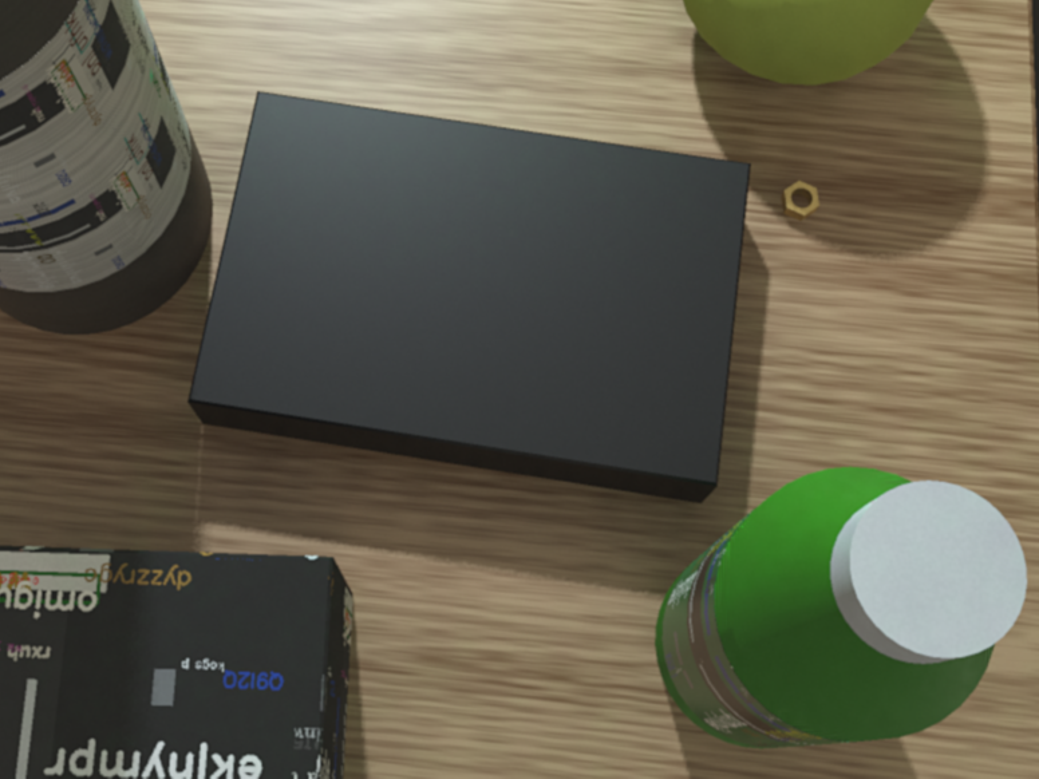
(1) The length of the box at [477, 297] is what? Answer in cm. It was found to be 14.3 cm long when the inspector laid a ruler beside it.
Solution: 14.3 cm
